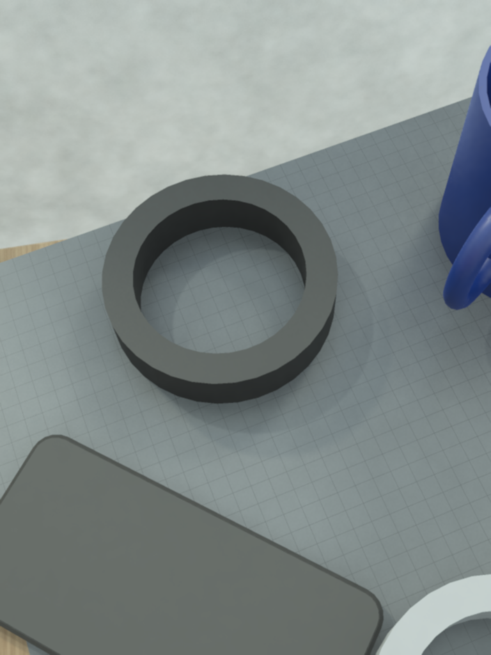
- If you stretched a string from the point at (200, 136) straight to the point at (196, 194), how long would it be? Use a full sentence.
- Taking depth into account, the point at (200, 136) and the point at (196, 194) are 48.1 cm apart.
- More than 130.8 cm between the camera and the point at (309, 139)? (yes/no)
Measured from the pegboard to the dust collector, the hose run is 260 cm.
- No.
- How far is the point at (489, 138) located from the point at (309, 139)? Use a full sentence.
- The straight-line distance between the point at (489, 138) and the point at (309, 139) is 58.3 cm.
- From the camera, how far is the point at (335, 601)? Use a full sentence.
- The camera depth at the point at (335, 601) is 34.6 cm.
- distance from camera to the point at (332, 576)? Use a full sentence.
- Along the camera's viewing axis, the point at (332, 576) is 35 cm out.
